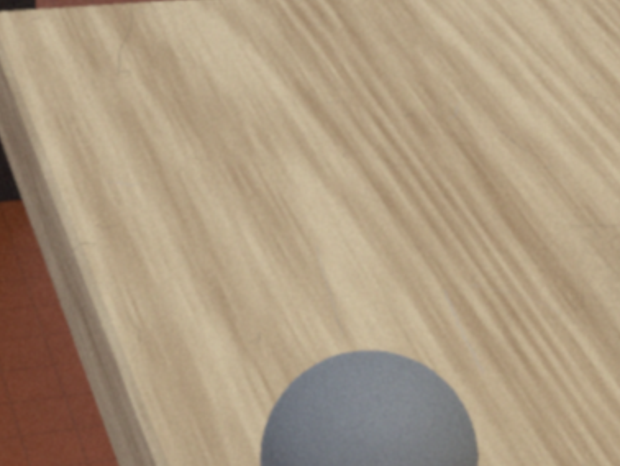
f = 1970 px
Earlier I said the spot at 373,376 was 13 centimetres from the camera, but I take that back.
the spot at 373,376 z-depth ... 37.2 centimetres
